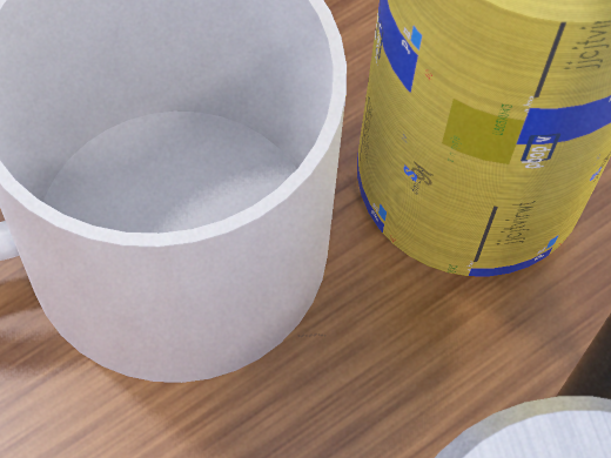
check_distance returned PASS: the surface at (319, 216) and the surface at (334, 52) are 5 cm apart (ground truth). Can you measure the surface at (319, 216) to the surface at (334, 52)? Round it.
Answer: 5 cm
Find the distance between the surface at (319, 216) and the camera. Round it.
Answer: About 38 cm
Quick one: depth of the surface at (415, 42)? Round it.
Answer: About 35 cm
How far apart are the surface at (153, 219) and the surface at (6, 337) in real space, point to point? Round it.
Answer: About 6 cm
